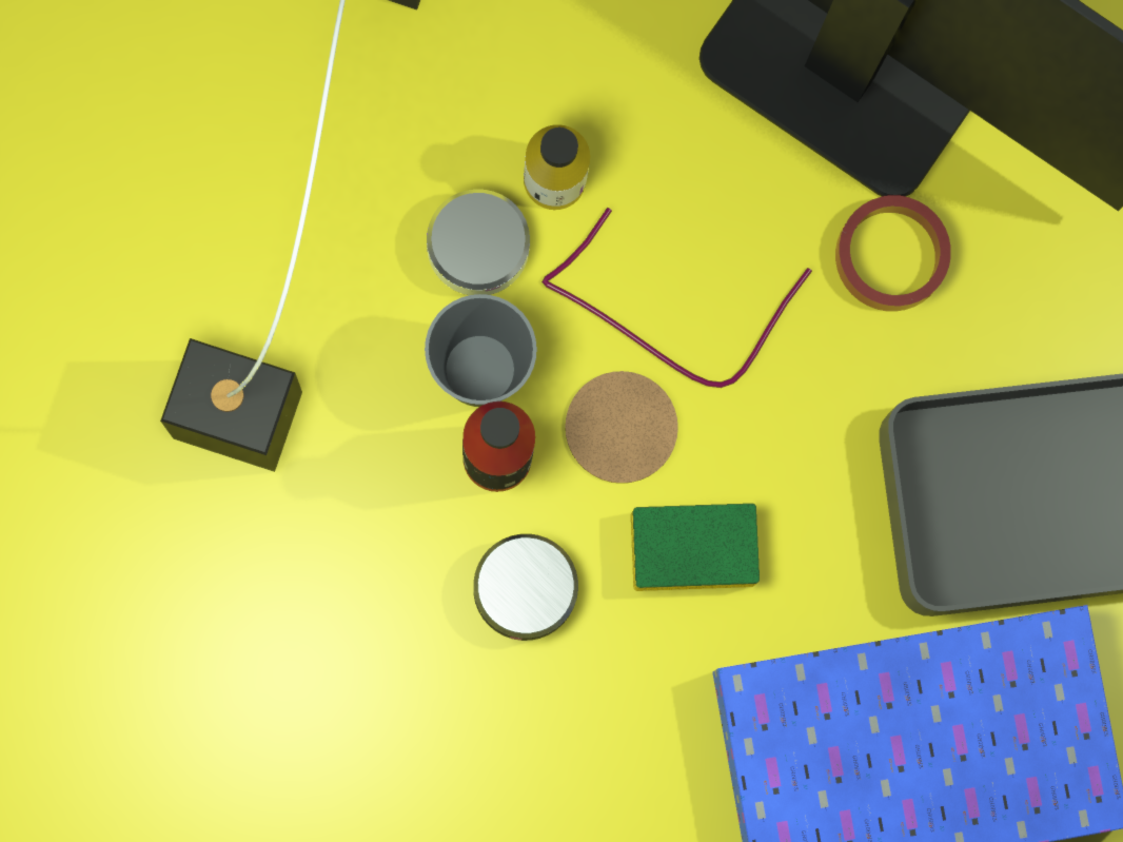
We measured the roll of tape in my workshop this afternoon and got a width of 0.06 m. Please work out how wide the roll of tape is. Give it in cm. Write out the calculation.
Physical size ≈ 6.0 cm (given)
No estimate is needed, so the answer is 6.0 cm.
